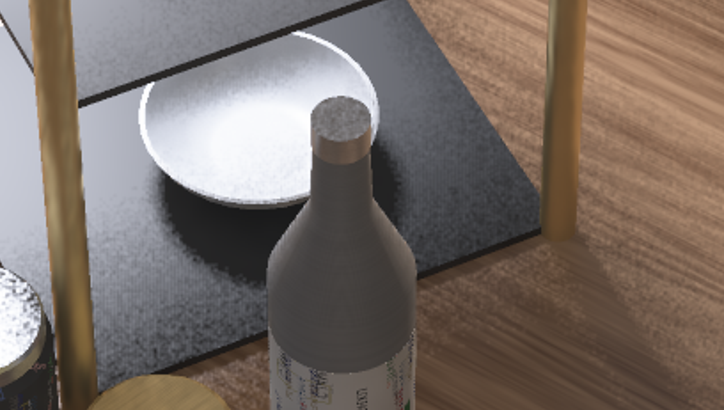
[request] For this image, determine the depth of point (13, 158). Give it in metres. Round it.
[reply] Roughly 2.6m from the viewpoint.
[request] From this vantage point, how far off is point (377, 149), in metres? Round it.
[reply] It's 2.6m away.
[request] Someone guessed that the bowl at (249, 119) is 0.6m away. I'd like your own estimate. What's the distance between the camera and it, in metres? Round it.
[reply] About 2.6m from the camera.
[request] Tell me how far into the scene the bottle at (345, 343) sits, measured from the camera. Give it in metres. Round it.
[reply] It's roughly 2.3m from the lens.
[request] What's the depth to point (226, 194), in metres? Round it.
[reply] Roughly 2.6m.
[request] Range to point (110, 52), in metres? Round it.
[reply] It's 2.3m away.
